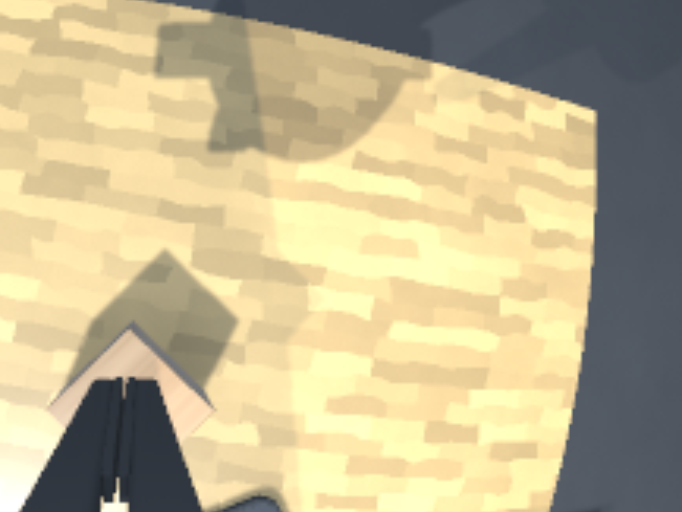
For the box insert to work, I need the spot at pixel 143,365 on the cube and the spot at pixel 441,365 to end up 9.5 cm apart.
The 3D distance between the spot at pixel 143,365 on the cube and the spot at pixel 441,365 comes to 15.7 cm.
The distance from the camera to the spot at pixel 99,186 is 25.2 cm.
